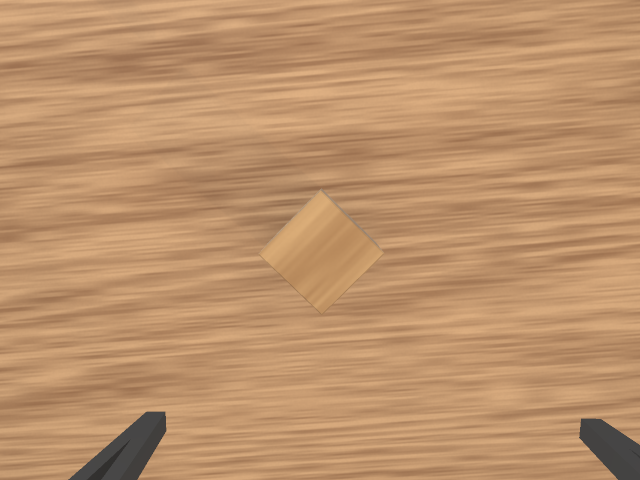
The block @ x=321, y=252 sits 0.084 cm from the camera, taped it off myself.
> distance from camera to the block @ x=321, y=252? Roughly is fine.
It looks closer to 13 cm, so I'd double-check that 0.084 cm.
